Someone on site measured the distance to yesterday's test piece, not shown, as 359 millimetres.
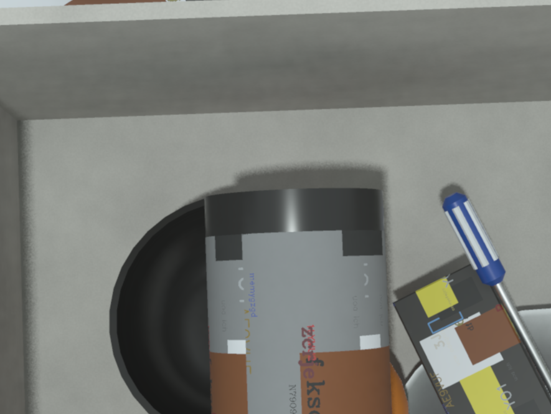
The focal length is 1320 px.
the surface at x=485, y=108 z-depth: 648 millimetres
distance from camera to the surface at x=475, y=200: 645 millimetres
